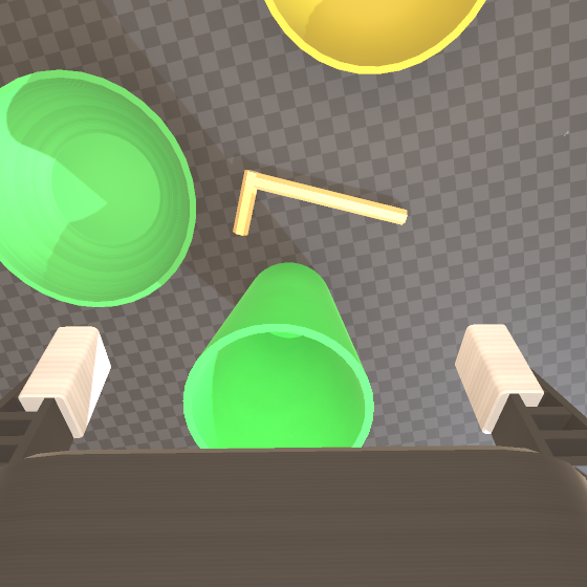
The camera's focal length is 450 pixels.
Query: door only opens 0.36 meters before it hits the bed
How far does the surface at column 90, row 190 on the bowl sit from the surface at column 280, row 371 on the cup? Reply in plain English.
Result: About 0.139 meters, straight-line.
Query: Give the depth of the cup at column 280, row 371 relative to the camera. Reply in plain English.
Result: It's 0.235 meters away.
